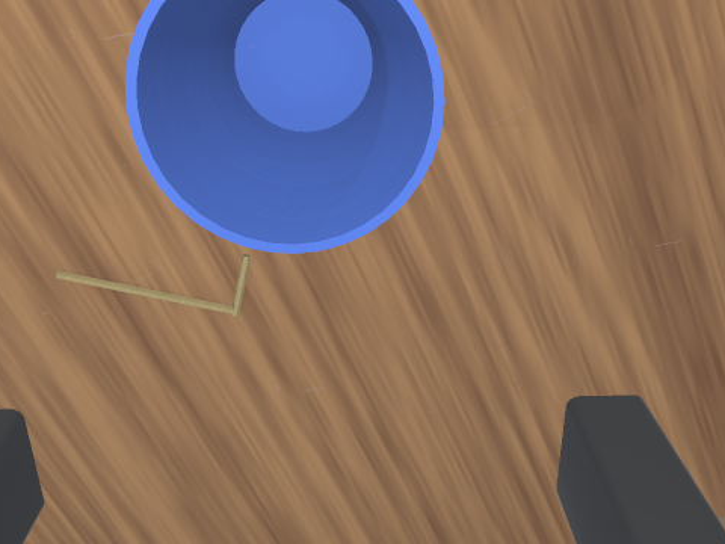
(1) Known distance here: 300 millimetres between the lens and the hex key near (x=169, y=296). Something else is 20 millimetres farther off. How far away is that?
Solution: 320 millimetres
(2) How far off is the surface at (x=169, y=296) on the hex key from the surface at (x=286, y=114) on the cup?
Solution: 88 millimetres
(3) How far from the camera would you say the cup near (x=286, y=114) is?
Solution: 273 millimetres
